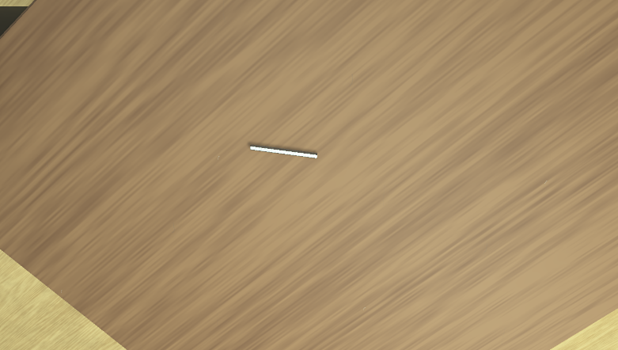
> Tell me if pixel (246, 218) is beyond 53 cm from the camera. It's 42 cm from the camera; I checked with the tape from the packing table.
no
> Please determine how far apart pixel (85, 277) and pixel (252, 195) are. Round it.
18 cm
